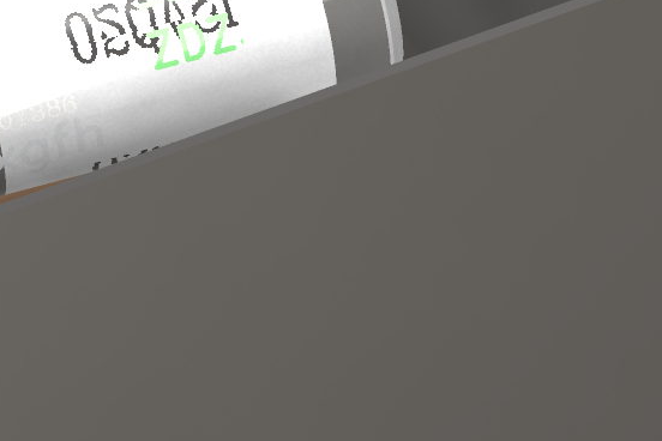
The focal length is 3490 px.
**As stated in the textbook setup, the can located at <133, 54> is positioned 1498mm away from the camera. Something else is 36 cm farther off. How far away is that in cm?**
185.8 cm.

